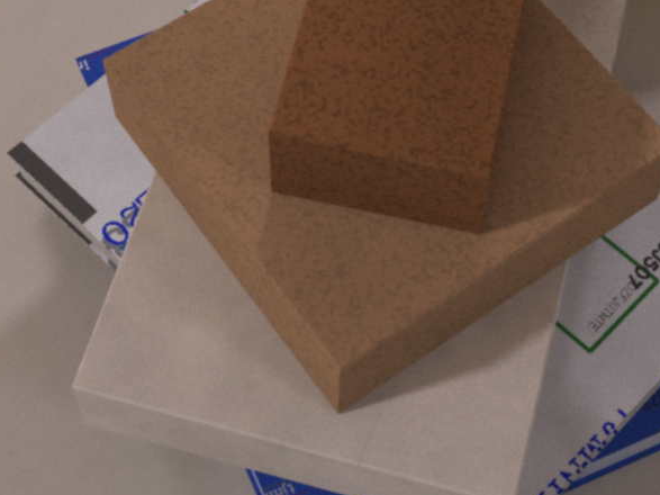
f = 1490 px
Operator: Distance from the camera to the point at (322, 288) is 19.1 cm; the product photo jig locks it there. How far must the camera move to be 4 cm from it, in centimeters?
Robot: 15.1 cm
